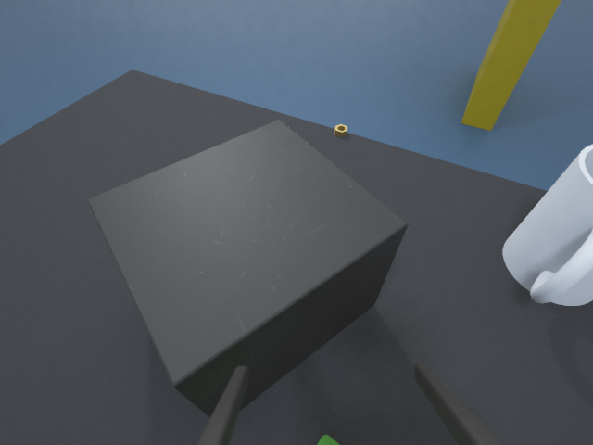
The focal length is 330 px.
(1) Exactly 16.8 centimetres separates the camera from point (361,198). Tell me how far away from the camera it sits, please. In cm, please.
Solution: 16.8 centimetres.
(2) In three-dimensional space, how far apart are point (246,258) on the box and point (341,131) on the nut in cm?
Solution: Roughly 24.3 centimetres.
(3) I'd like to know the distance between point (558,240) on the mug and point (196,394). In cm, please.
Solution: Roughly 22.3 centimetres.
